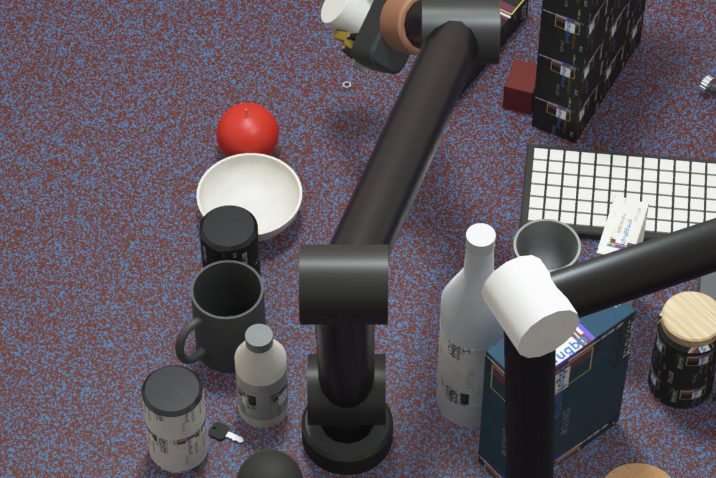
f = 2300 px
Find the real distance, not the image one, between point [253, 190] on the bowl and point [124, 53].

Approximately 0.28 m

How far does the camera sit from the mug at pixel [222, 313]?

Approximately 2.65 m

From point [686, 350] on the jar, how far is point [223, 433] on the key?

Approximately 0.52 m

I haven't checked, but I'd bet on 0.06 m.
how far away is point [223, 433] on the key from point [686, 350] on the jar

Approximately 0.52 m

